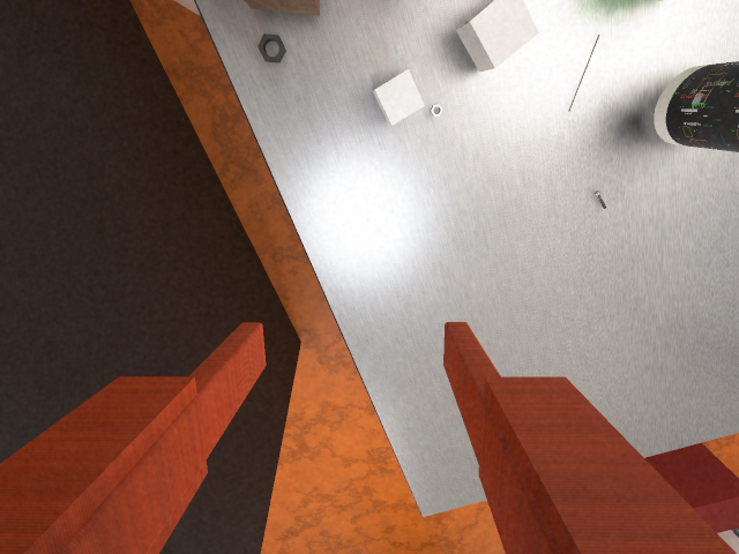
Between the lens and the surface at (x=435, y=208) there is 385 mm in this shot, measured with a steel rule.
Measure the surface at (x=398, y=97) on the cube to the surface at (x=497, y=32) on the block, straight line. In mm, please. Straight line: 86 mm.
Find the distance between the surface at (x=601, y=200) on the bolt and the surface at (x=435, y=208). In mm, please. I get 170 mm.
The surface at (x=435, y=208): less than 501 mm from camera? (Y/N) Y
